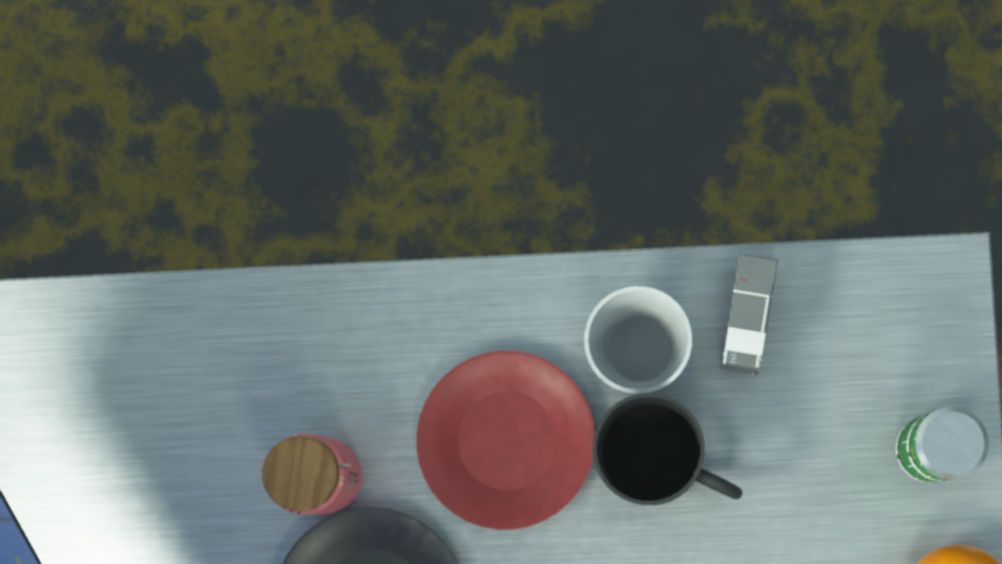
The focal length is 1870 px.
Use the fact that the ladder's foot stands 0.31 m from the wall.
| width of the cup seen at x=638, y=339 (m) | 0.08 |
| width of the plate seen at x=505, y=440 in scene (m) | 0.14 |
